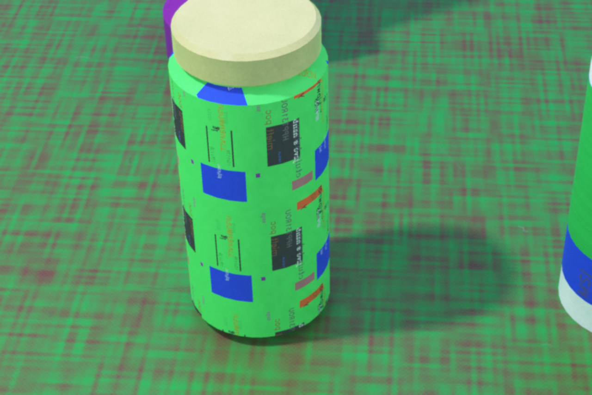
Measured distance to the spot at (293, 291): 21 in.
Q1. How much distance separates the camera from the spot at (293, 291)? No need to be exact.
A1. 21 in

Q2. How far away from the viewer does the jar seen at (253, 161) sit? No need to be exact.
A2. 19 in

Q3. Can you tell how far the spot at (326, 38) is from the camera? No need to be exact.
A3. 30 in

